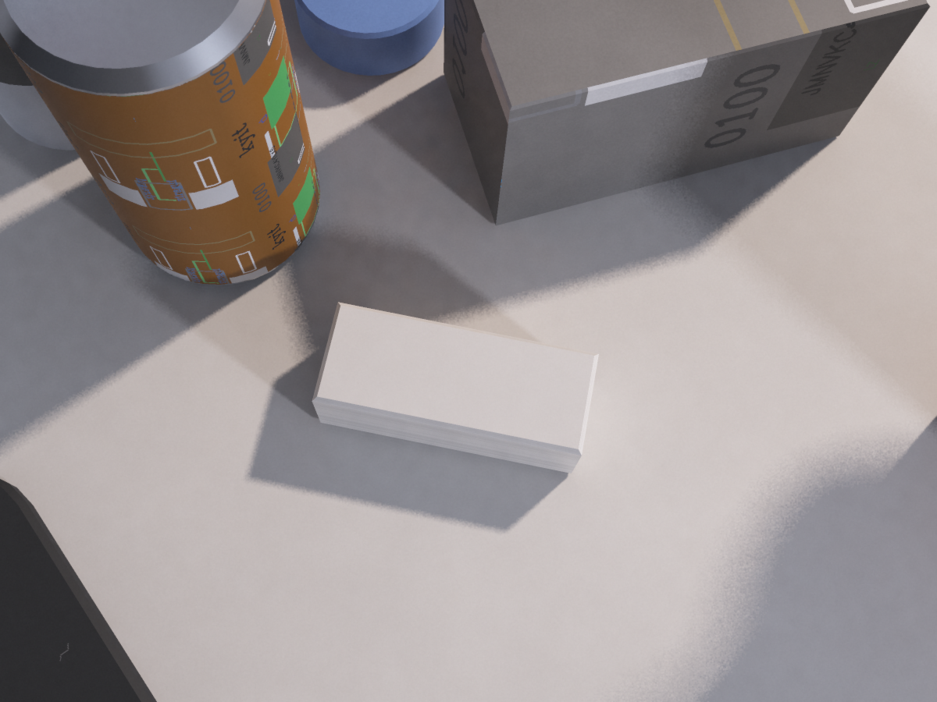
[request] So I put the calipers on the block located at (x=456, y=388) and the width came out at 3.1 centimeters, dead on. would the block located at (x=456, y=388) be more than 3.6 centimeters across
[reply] no
